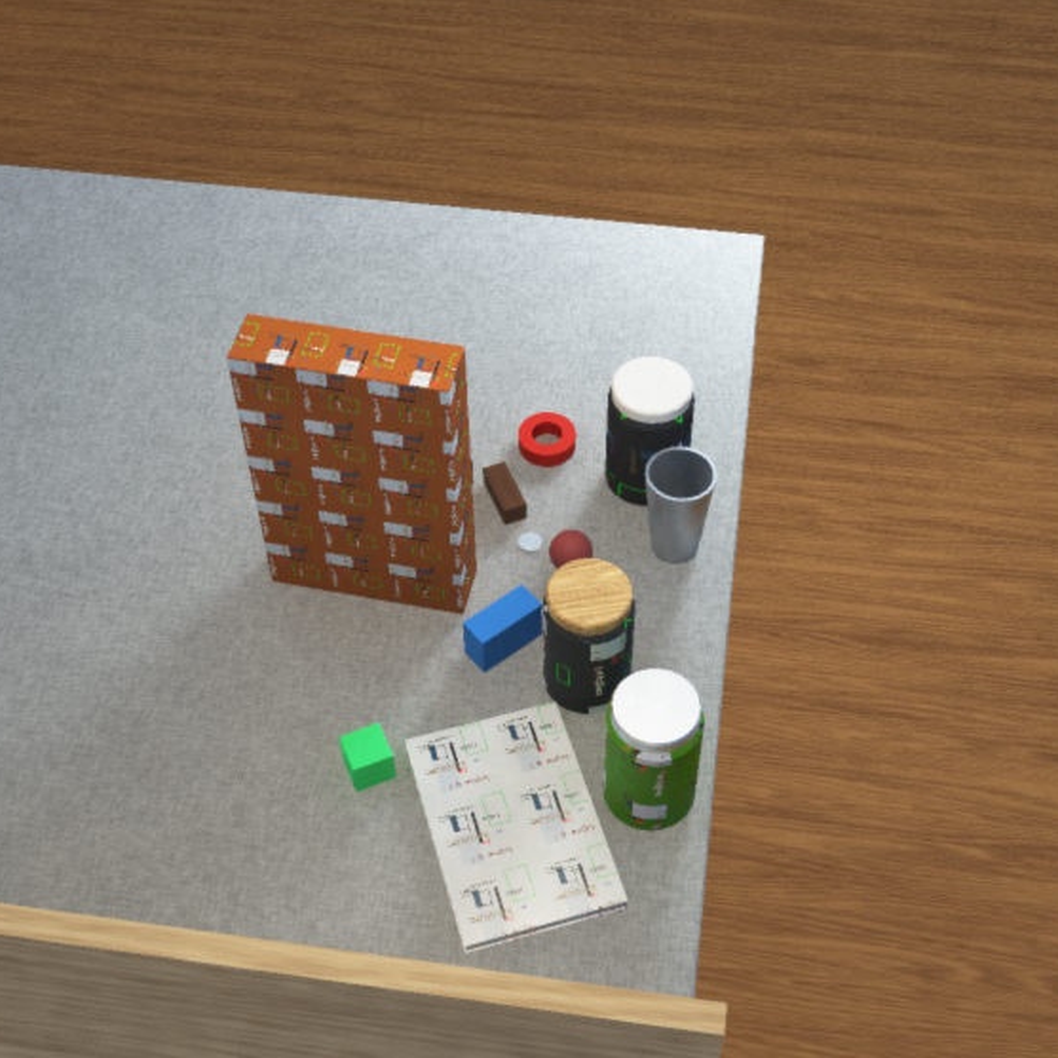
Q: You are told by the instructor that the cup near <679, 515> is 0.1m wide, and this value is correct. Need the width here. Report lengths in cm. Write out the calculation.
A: True span ≈ 10.0 cm (your figure)
No estimate is needed, so the answer is 10.0 cm.
